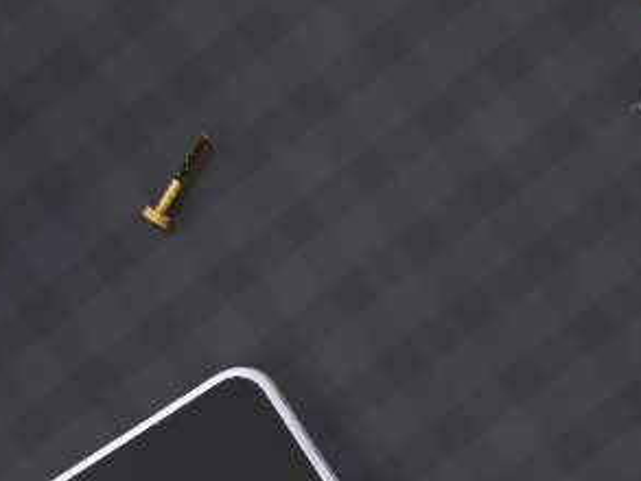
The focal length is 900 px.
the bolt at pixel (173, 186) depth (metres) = 0.255
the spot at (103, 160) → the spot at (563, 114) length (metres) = 0.127
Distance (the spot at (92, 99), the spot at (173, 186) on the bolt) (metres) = 0.034
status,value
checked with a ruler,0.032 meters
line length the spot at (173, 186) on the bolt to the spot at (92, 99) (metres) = 0.032
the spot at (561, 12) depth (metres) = 0.235
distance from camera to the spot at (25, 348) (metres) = 0.249
